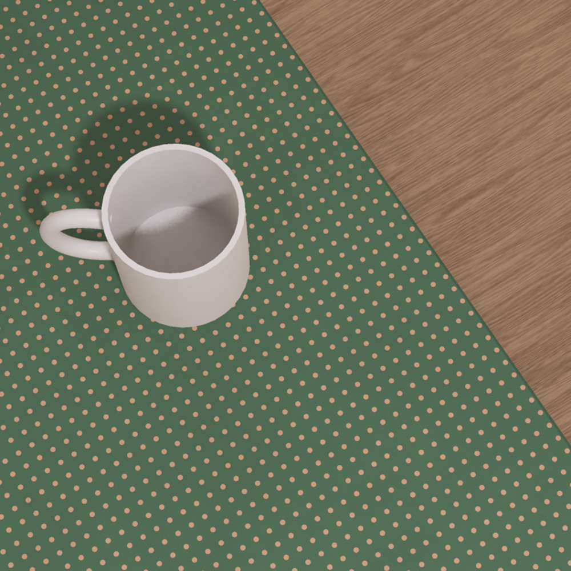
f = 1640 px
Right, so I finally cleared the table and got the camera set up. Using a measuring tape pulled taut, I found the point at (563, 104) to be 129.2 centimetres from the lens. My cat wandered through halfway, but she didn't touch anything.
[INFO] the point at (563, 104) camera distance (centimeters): 129.2
